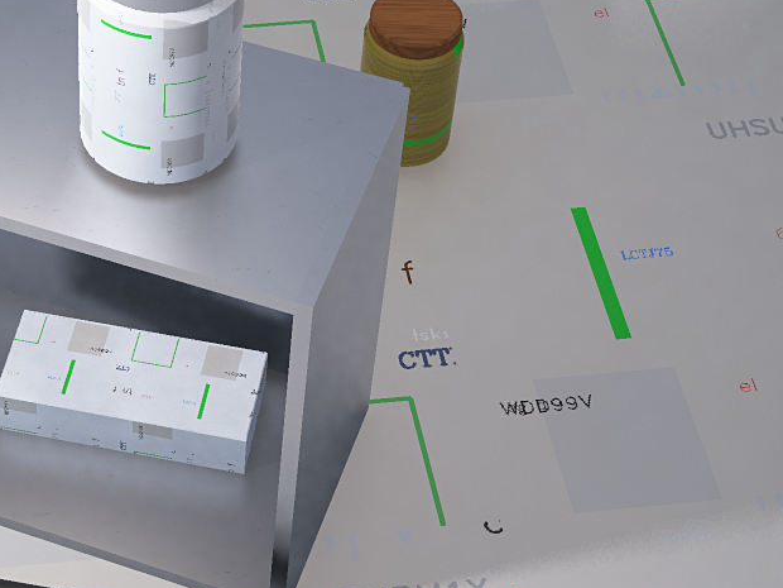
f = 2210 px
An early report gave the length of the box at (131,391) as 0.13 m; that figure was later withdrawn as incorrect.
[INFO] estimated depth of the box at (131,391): 1.45 m
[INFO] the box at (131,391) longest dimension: 0.17 m
